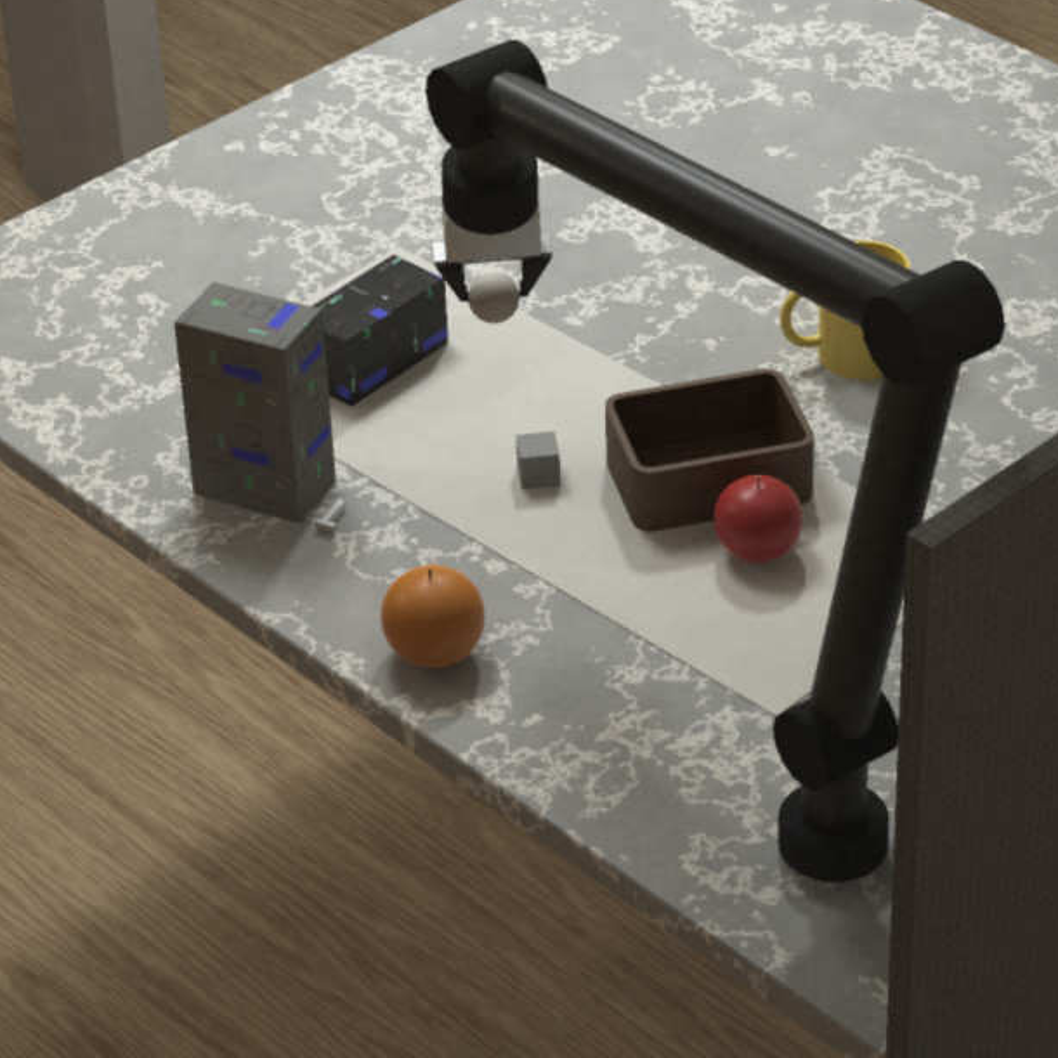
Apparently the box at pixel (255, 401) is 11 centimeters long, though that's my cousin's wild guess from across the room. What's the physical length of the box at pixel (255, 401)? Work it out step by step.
Distance ≈ 287.5 cm
Endpoints: (245, 291), (264, 512)
Size in the image = √((264 - 245)² + (512 - 291)²) = 222 px
Focal length ≈ 3510 px
Physical size = distance × size in the image / focal length = 287.5 × 222 / 3510 = 18.2 cm
